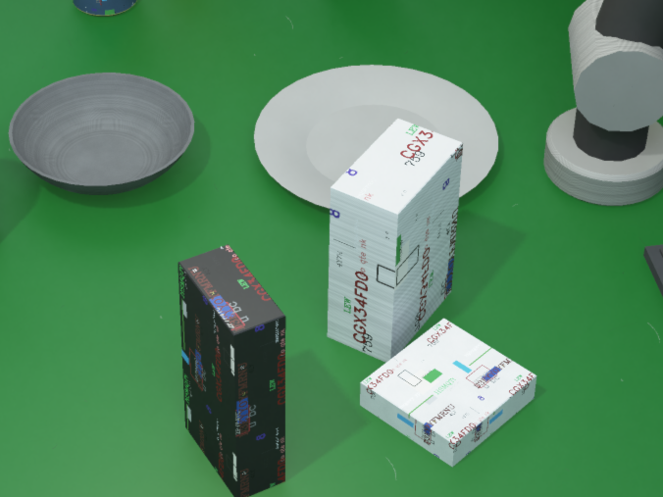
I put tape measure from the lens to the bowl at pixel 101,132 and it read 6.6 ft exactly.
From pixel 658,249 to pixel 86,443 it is 1.9 ft.
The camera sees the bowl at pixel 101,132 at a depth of 6.6 ft.
